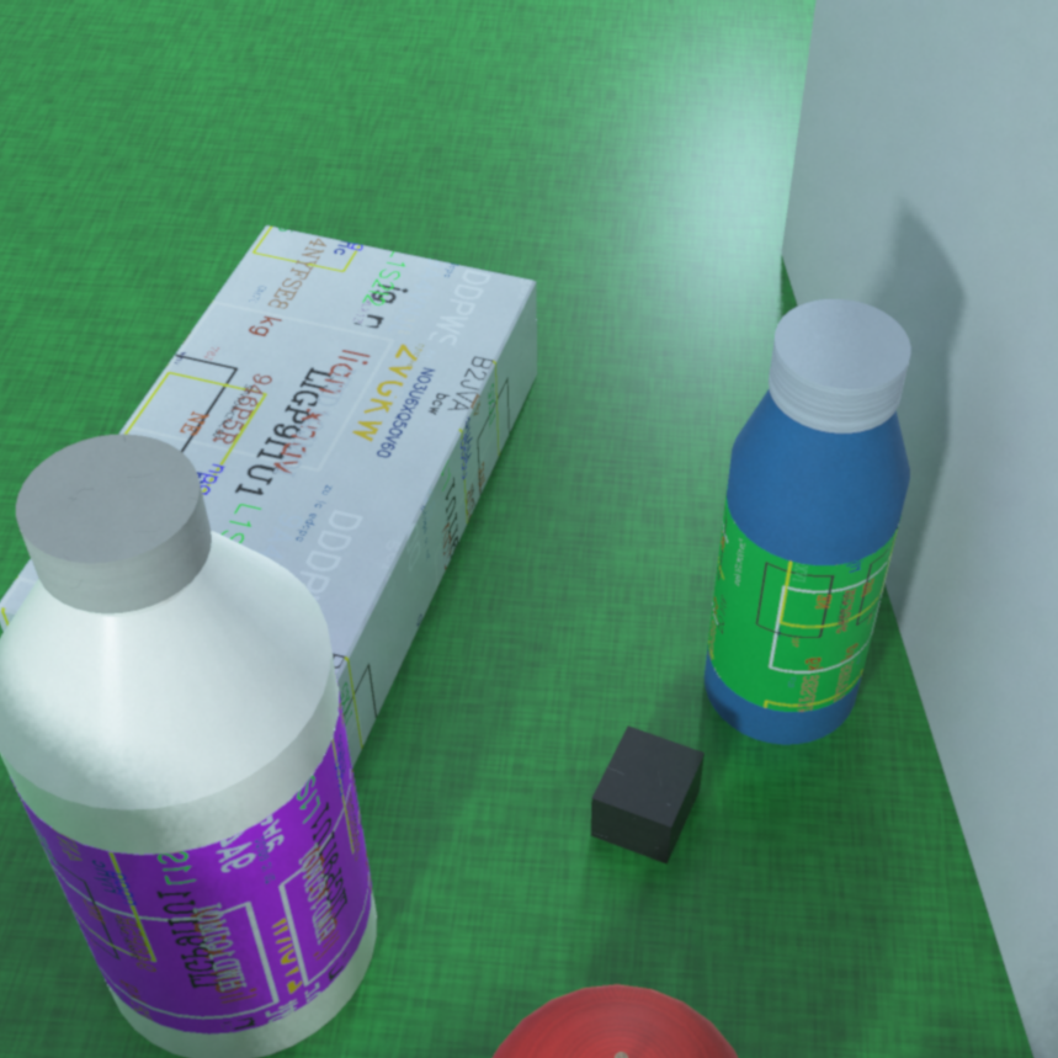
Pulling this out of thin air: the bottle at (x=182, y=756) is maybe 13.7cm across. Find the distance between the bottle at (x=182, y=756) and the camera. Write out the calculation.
Actual size ≈ 6.2 cm
Edge pixels: (28, 814), (336, 675)
Size in the image = √((336 − 28)² + (814 − 675)²) = 338 px
Focal length ≈ 1570 px
Depth = focal length × actual size / size in the image = 1570 × 6.2 / 338 = 28.8 cm
